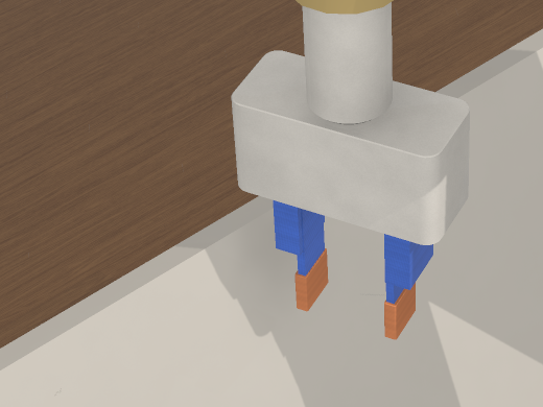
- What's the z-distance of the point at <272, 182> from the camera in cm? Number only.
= 106.1
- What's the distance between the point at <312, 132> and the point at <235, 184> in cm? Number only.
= 204.5
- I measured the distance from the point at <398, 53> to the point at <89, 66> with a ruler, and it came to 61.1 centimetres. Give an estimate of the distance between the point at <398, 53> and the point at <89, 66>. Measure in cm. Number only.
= 61.1
